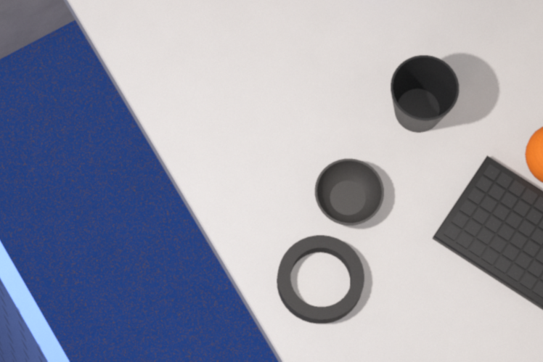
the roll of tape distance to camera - 11.3 ft
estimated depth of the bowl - 11.5 ft
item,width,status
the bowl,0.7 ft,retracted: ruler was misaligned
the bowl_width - 0.3 ft
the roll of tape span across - 0.4 ft
